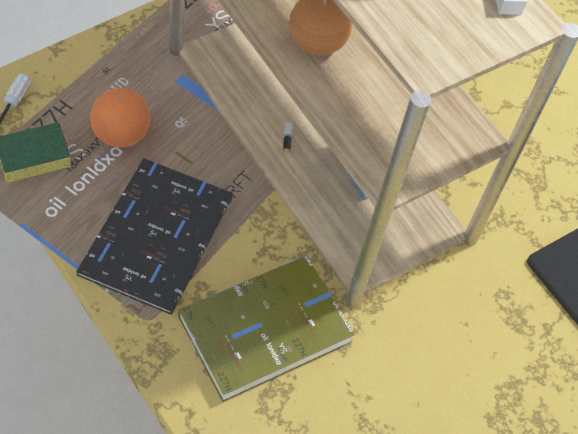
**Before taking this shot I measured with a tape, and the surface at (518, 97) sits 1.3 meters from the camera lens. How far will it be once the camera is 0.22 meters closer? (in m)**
1.08

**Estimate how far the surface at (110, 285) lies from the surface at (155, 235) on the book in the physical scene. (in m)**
0.08

